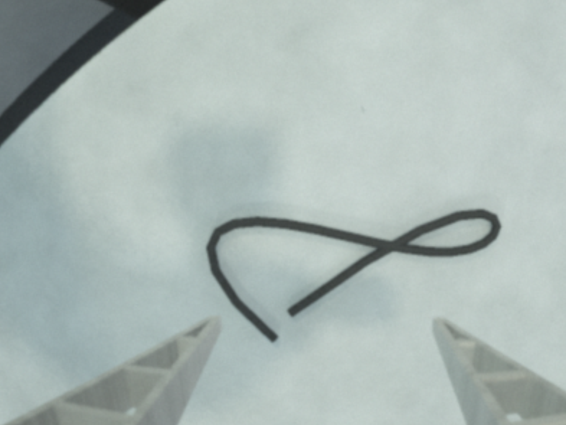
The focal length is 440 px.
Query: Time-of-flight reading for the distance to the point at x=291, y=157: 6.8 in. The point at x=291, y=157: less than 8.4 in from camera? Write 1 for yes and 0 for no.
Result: 1
